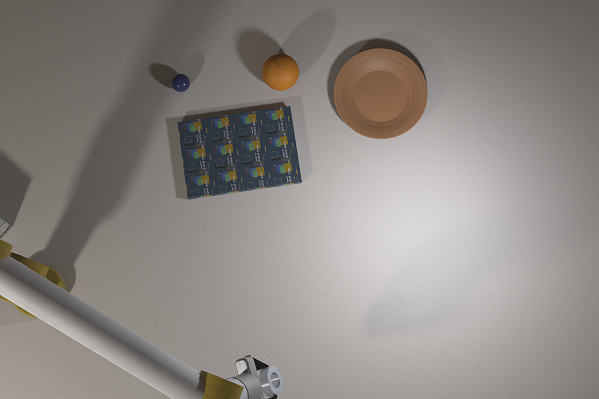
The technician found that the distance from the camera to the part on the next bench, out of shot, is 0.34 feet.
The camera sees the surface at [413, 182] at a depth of 8.8 feet.
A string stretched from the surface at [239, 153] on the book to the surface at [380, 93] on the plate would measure 1.1 feet.
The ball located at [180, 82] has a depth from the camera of 8.8 feet.
